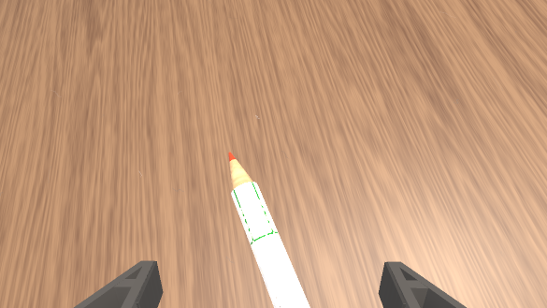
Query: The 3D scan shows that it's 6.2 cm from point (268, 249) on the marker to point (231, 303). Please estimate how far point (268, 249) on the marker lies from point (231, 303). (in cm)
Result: 6.2 centimeters
